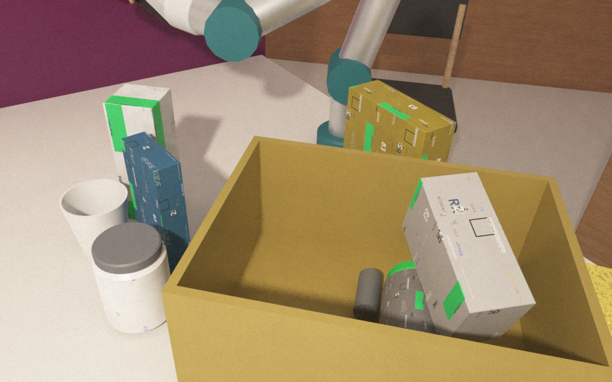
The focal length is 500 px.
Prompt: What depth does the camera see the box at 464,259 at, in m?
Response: 0.487m.

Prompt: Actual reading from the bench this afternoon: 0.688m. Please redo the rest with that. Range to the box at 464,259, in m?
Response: 0.688m.

